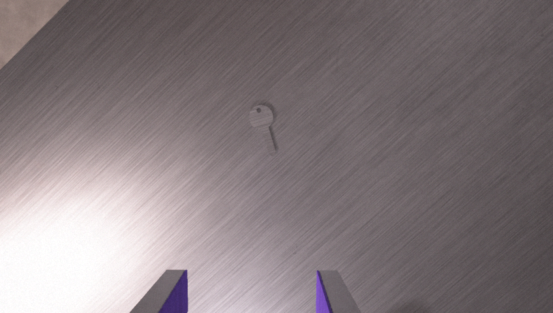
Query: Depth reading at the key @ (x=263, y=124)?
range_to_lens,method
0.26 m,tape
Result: 0.26 m
